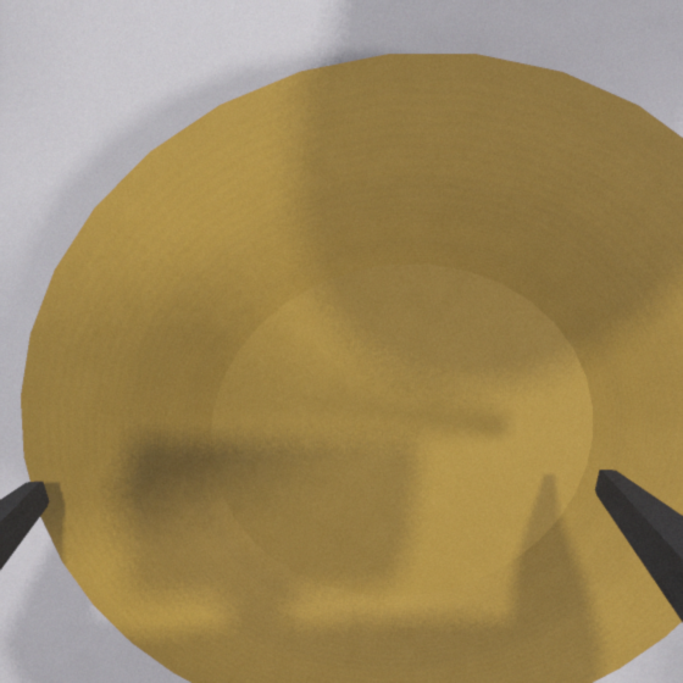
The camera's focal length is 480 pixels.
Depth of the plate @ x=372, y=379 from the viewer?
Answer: ~95 mm
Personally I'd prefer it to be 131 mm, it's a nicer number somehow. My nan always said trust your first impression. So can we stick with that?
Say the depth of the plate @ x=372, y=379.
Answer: ~95 mm
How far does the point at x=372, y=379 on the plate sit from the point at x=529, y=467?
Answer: ~40 mm
